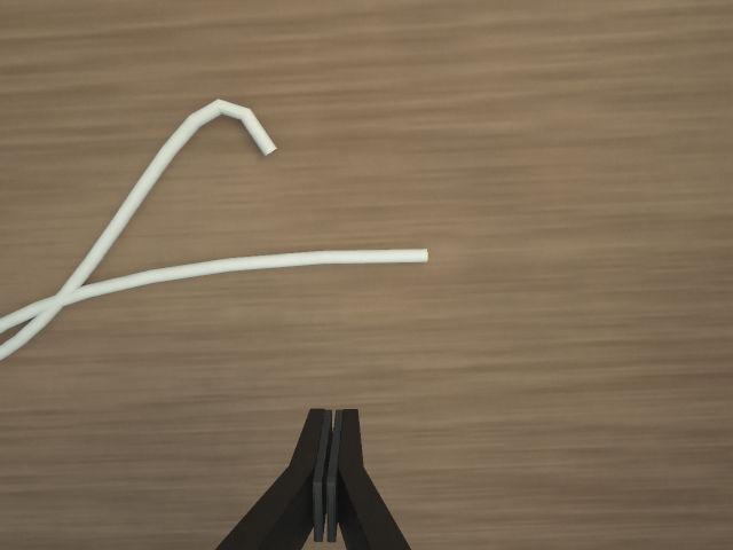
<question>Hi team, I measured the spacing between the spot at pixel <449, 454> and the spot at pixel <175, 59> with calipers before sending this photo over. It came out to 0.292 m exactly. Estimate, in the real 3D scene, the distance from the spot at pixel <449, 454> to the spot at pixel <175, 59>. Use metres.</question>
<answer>0.292 m</answer>
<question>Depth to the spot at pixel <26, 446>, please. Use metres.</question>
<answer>roughly 0.344 m</answer>
